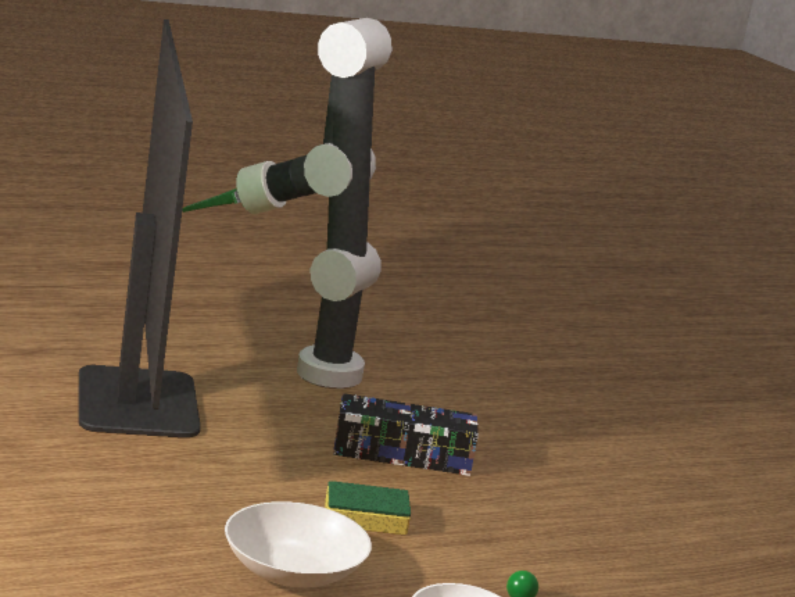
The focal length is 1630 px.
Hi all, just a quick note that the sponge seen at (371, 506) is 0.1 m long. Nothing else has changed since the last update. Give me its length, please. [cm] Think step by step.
Physical size = 10.0 cm (from the question)
Answer: 10.0 cm
